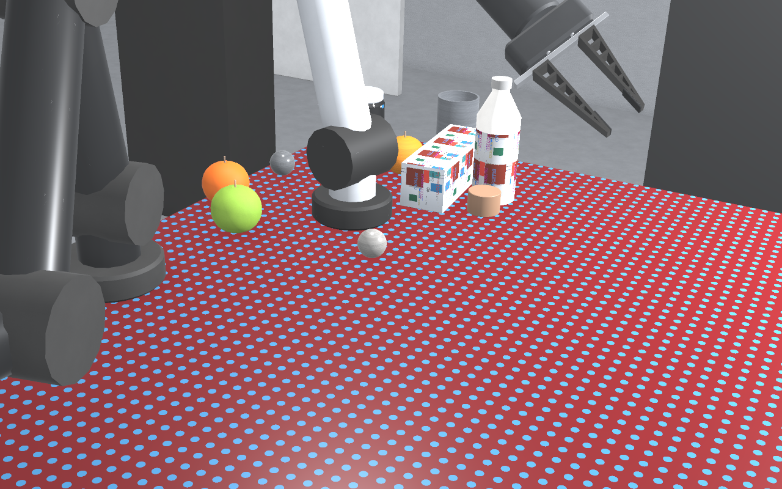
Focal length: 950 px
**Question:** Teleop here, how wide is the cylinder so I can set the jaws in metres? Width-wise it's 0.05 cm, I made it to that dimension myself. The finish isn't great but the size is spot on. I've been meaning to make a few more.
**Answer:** I think there's been a mix-up: it looks like 0.05 meters, not 0.05 cm.

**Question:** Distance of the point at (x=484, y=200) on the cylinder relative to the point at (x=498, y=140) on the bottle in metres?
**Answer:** 0.09 meters.

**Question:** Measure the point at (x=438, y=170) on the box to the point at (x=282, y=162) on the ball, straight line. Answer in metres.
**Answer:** 0.27 meters.

